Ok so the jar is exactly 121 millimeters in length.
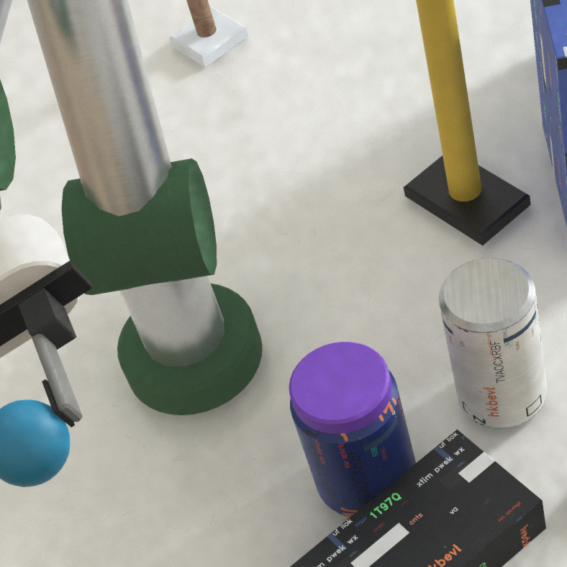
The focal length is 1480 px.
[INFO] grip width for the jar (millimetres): 77
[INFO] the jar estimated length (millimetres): 121
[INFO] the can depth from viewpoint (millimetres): 1081
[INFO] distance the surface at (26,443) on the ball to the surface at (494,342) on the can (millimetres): 432
